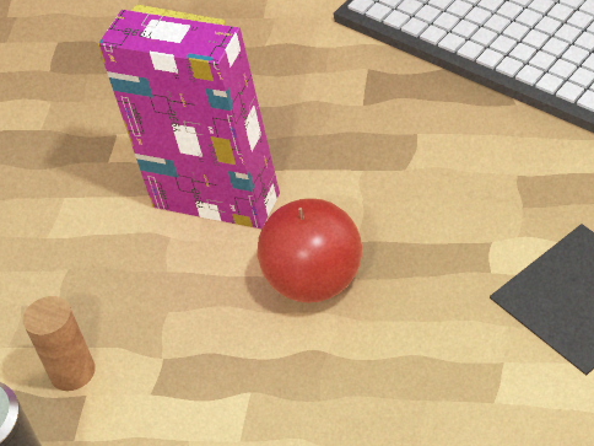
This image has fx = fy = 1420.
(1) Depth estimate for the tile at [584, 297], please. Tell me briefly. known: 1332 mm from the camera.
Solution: Using the given value, 1332 mm.
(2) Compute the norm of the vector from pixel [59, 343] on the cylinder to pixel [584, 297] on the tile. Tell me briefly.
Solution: Straight line: 488 mm.
